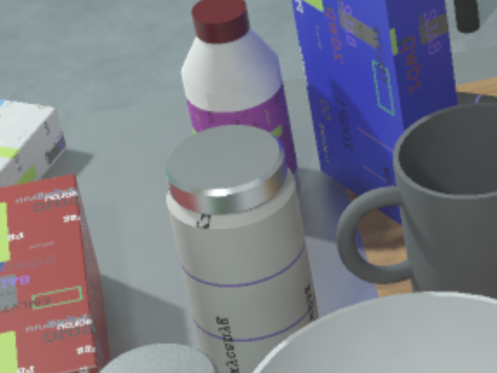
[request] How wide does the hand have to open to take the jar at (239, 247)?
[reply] The width across the jar at (239, 247) works out to 6.2 cm.
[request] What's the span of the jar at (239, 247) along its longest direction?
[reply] Along its longest axis, the jar at (239, 247) measures 11.6 cm.
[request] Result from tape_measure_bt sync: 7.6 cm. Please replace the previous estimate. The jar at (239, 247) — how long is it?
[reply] The overall length of the jar at (239, 247) works out to 7.6 cm.
